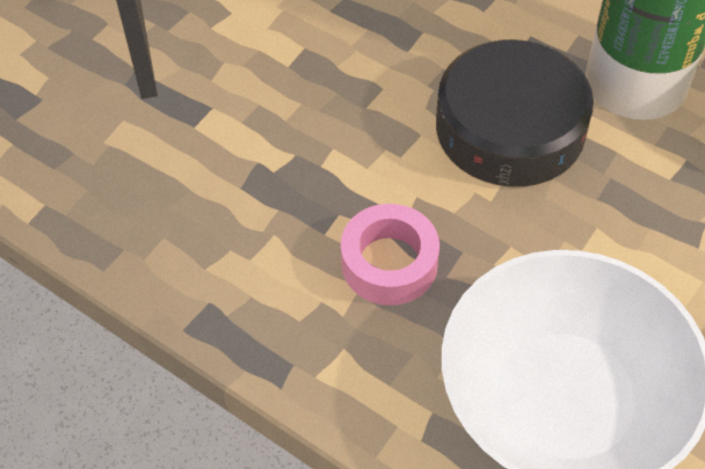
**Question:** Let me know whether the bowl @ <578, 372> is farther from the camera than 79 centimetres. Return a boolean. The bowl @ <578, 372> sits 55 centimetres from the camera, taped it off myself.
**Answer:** false

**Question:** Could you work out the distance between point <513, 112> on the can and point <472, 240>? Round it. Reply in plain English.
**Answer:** It comes to 7 centimetres.

